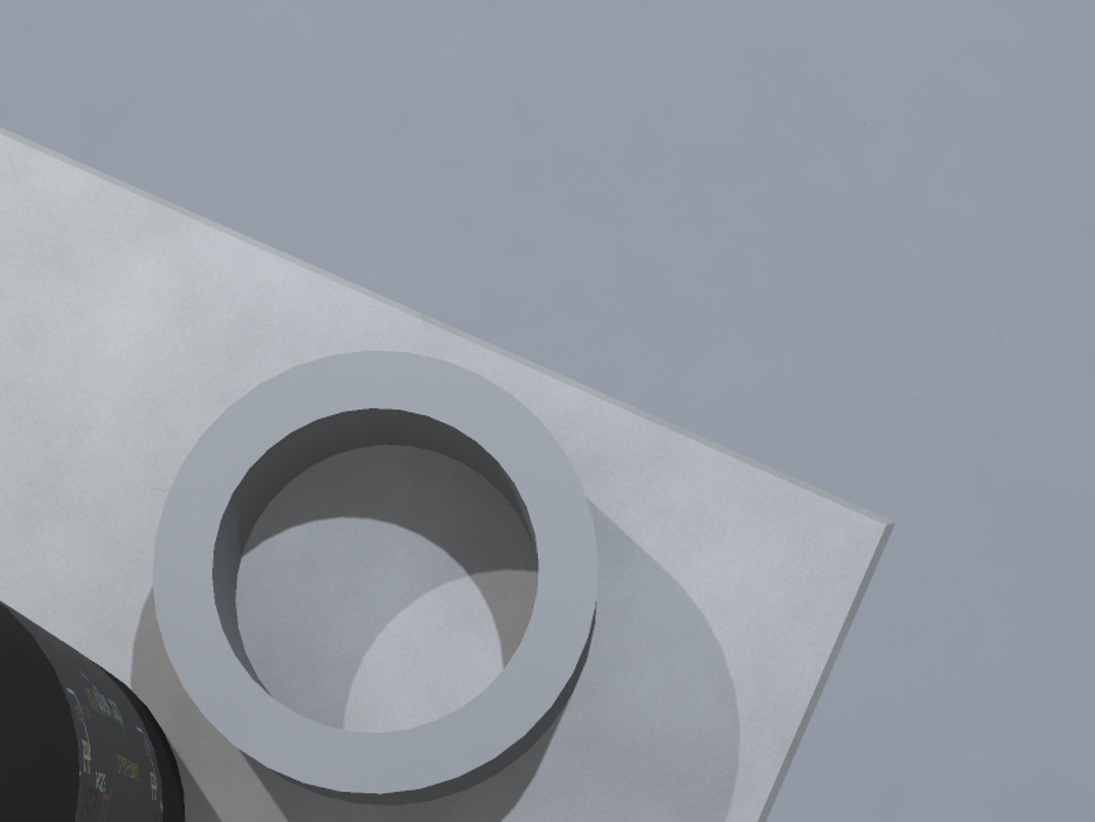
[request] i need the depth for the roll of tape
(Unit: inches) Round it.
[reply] The distance from the camera to the roll of tape is 27 inches.
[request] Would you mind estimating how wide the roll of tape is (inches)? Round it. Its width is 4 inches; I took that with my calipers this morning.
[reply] Width-wise, the roll of tape comes in at 4 inches.
